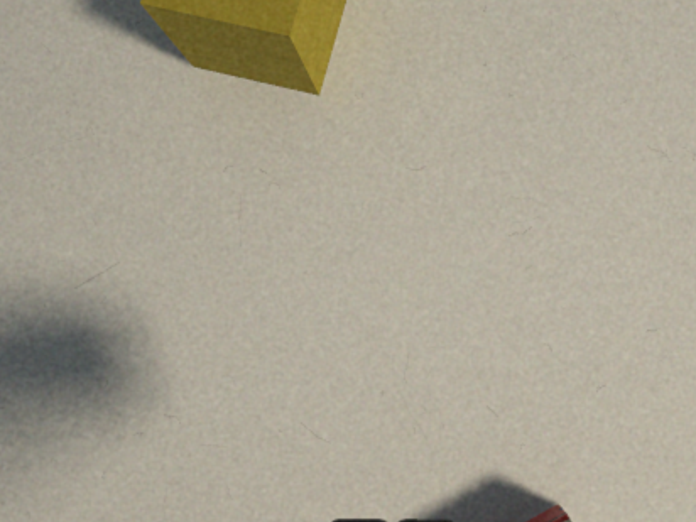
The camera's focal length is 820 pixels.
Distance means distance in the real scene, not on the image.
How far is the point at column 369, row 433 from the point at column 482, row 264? approximately 5.3cm
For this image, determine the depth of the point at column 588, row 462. approximately 20.3cm
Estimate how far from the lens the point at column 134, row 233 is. approximately 23.1cm
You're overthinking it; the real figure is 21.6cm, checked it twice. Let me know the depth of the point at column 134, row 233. 21.6cm
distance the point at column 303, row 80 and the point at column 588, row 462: approximately 11.5cm
